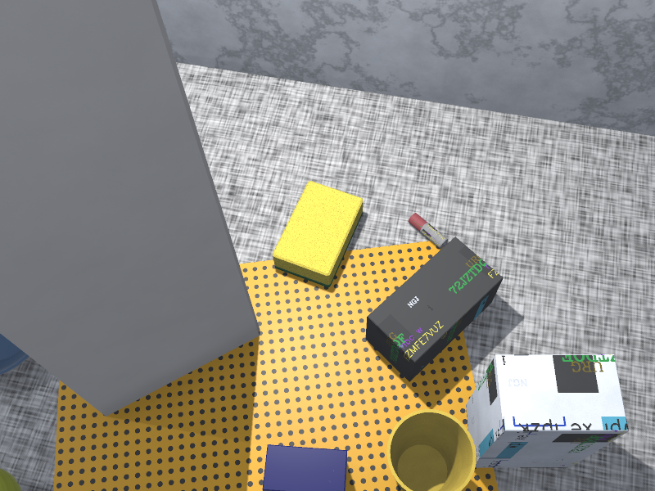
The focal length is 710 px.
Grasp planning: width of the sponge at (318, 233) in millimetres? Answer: I'd estimate 73 mm.
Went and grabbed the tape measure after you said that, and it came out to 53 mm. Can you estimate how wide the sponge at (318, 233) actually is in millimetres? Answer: Using the given value, 53 mm.
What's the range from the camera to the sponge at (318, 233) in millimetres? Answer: Depth: 580 mm.
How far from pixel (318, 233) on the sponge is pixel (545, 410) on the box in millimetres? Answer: I get 239 mm.
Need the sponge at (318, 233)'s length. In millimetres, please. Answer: It's 81 mm long.
